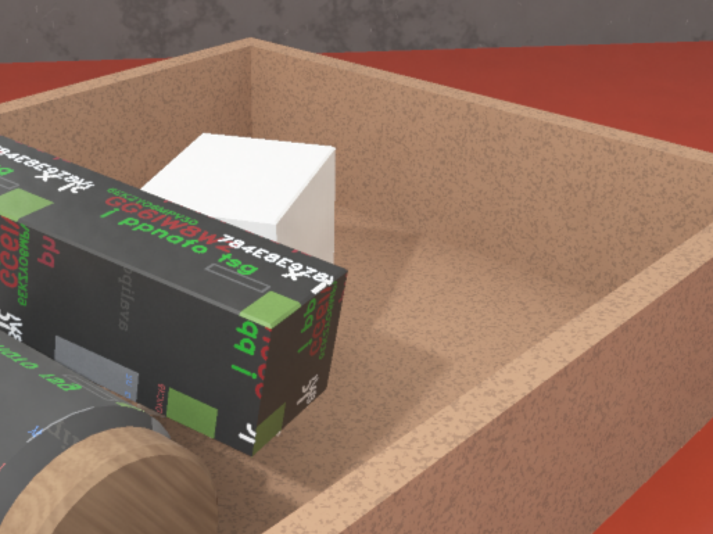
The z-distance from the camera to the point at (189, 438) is 39.6 centimeters.
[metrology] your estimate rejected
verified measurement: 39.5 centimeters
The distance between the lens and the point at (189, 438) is 39.5 centimeters.
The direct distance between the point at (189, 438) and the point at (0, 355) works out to 10.8 centimeters.
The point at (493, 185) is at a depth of 51.6 centimeters.
